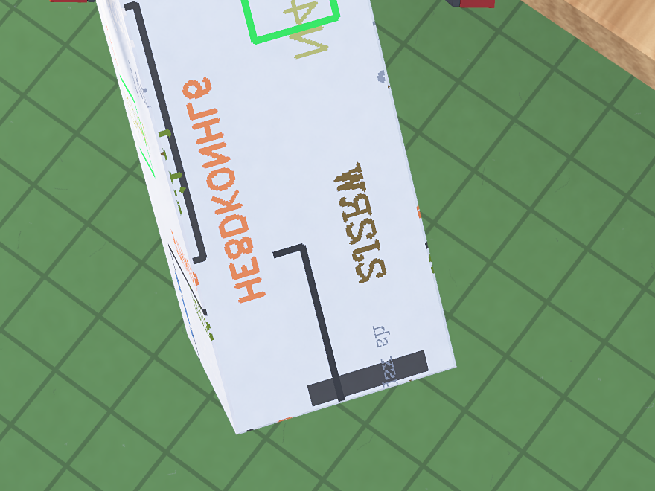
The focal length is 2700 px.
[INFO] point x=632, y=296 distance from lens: 185 centimeters
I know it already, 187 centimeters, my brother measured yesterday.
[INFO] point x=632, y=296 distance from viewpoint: 187 centimeters
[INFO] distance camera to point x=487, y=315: 187 centimeters
